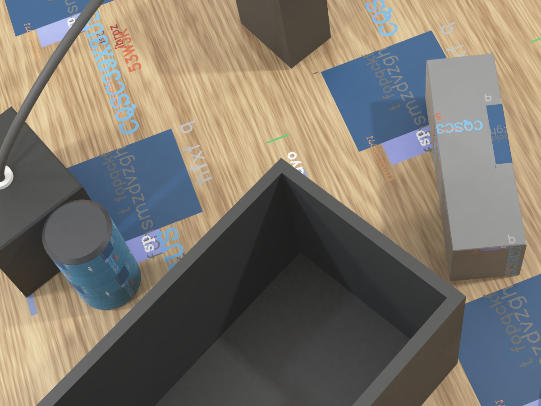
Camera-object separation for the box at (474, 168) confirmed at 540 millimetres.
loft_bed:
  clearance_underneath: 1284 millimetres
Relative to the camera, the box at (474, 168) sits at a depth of 540 millimetres.
